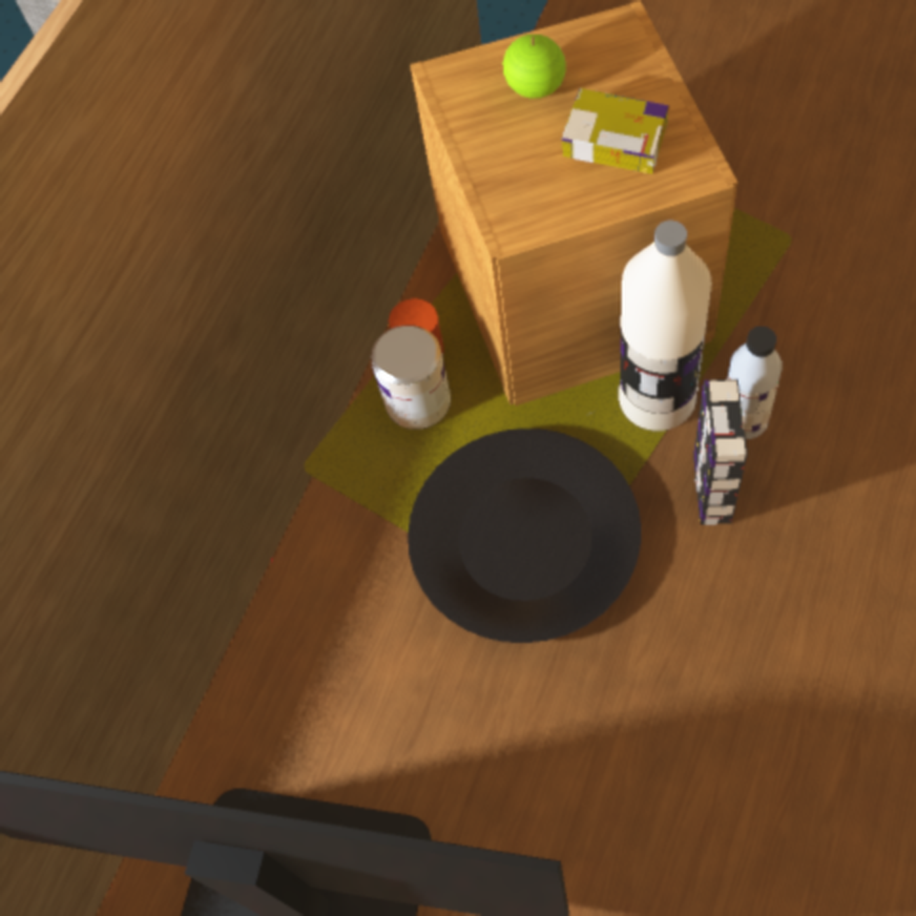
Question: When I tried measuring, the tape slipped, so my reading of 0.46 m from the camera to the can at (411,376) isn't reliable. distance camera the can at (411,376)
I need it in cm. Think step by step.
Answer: Real span: about 6.9 cm
Endpoints: (380, 383), (444, 370)
Span in the image = sqrt((444 - 380)^2 + (383 - 370)^2) = 65 px
Focal length: about 1290 px
Depth = focal length * real span / span in the image = 1290 * 6.9 / 65 = 136.9 cm
